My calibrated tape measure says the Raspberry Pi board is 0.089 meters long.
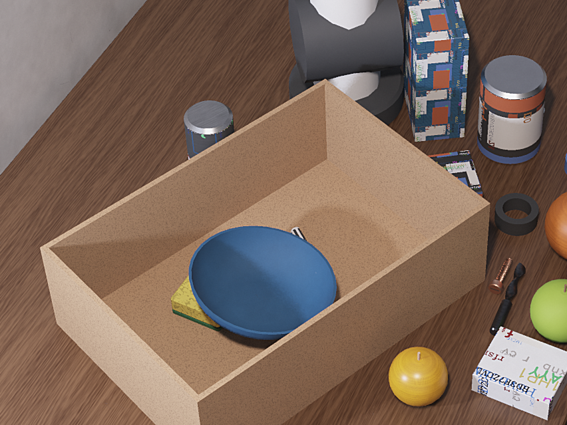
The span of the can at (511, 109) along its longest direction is 0.13 meters.
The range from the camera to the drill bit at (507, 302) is 1.71 meters.
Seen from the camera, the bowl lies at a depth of 1.72 meters.
